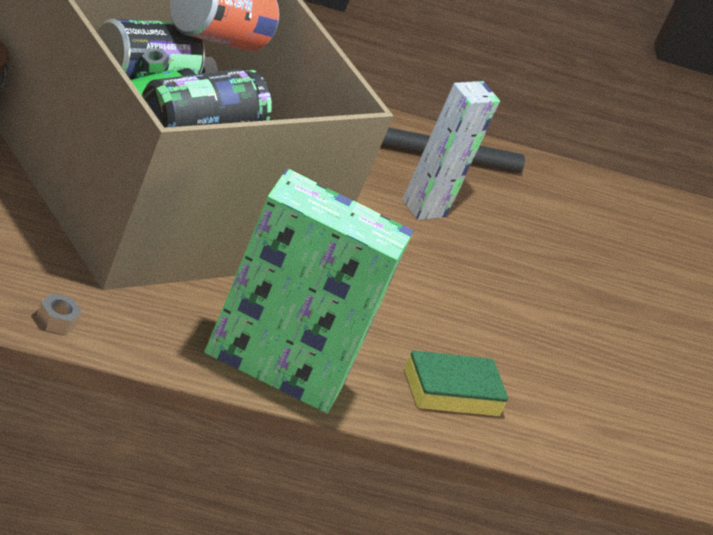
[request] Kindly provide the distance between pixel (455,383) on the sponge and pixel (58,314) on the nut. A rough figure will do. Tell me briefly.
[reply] Roughly 0.4 m.
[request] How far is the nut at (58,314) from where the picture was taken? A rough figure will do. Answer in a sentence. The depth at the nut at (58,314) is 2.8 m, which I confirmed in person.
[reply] No need to estimate: it's 2.8 m.
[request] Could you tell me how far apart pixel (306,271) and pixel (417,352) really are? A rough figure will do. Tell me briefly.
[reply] 0.2 m
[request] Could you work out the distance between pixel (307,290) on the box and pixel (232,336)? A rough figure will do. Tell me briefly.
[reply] Straight line: 0.1 m.
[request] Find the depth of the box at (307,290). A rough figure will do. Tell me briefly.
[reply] 2.8 m from the camera.
